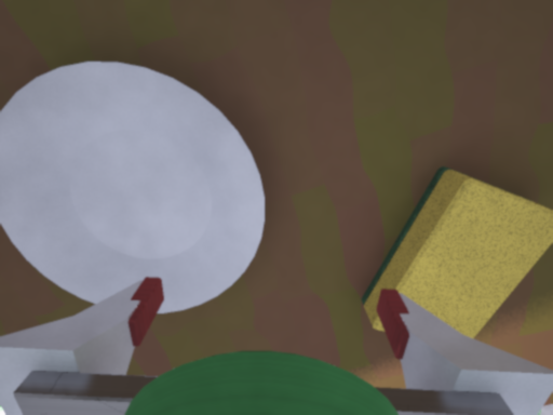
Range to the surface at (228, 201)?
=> ~17.9 cm
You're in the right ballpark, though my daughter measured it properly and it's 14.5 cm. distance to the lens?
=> 14.5 cm
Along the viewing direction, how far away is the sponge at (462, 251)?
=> ~14.2 cm
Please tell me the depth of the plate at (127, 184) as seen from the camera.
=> ~14.5 cm
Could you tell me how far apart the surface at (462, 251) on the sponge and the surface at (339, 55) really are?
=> ~10.9 cm
